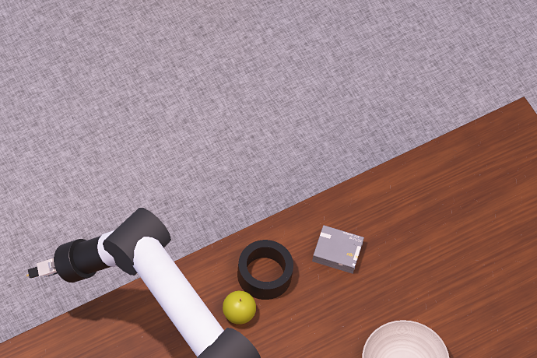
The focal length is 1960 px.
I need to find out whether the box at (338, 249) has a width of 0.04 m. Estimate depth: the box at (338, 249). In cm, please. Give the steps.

True size ≈ 8.3 cm
Opposite edges: (317, 243), (358, 255)
Apparent size = √((358 - 317)² + (255 - 243)²) = 43 px
Depth = focal length × true size / apparent size = 1960 × 8.3 / 43 = 378.3 cm
